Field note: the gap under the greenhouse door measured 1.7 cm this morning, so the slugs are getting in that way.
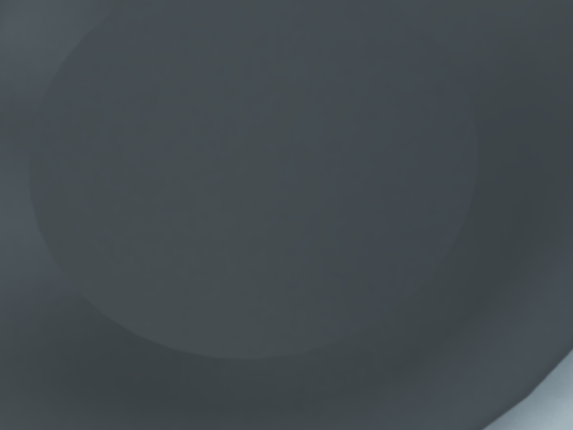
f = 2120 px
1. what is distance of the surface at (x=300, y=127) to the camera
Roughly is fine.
approx. 68 cm
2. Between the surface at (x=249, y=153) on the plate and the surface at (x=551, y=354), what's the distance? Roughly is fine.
approx. 12 cm
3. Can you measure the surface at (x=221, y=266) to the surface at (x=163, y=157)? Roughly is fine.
approx. 4 cm
